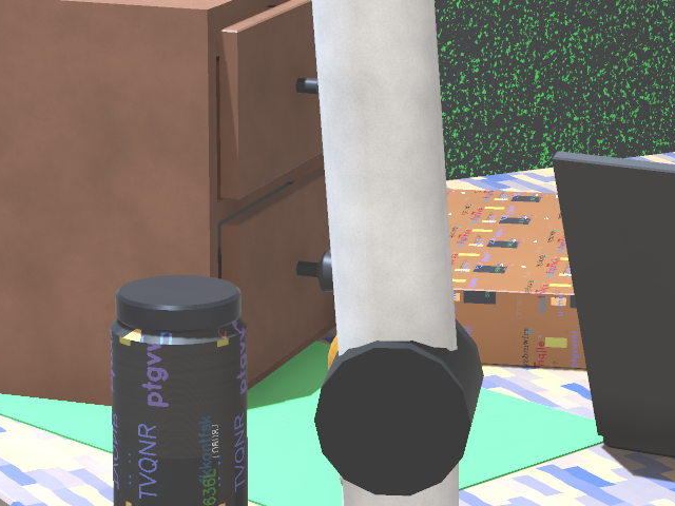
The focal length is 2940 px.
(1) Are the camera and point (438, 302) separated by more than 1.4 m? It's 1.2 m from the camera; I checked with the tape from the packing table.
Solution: nope
